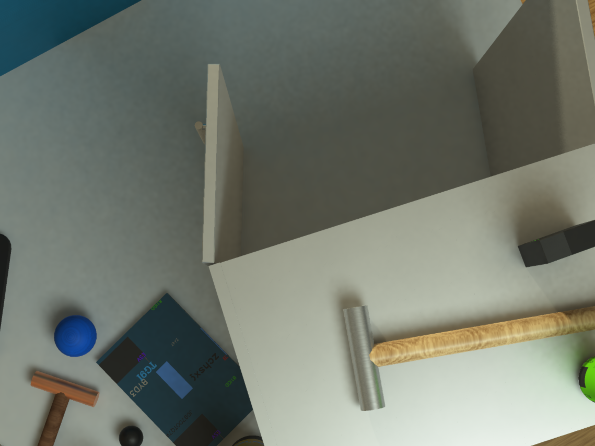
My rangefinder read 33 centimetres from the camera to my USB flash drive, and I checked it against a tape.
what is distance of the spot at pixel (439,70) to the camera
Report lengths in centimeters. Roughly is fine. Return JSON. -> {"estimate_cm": 155}
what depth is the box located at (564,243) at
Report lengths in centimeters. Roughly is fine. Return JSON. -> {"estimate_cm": 91}
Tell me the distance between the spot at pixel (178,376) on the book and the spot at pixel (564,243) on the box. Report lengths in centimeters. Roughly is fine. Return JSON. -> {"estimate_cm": 78}
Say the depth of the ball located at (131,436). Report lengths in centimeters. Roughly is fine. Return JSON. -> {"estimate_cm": 145}
